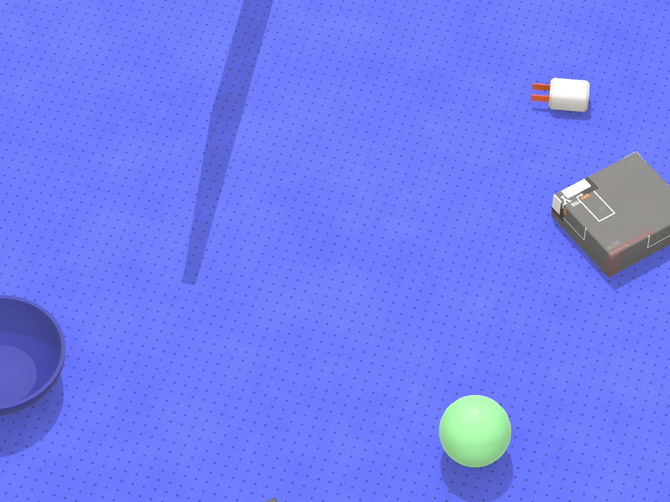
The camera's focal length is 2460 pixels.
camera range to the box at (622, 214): 1.96 m
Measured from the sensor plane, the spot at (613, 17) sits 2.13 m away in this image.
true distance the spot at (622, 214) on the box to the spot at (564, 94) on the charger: 0.14 m
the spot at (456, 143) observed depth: 2.04 m
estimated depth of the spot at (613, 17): 2.13 m
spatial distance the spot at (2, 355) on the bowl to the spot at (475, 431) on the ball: 0.38 m
